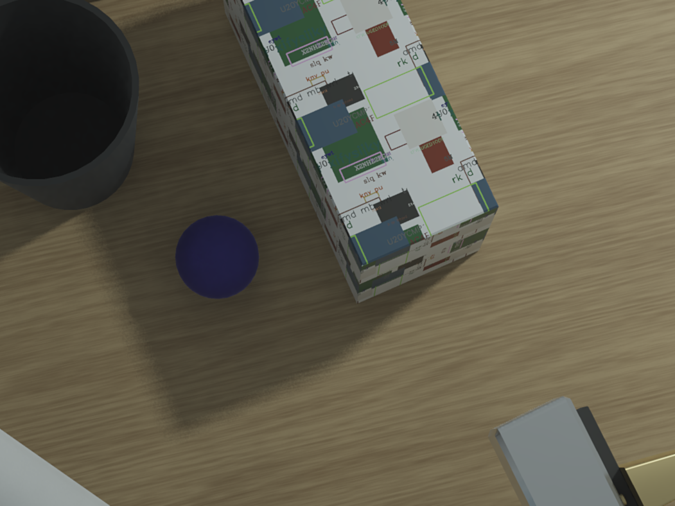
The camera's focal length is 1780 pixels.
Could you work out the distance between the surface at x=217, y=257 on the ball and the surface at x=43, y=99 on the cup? 128 mm
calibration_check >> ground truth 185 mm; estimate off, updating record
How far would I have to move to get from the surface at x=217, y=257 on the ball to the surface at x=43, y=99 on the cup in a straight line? 185 mm
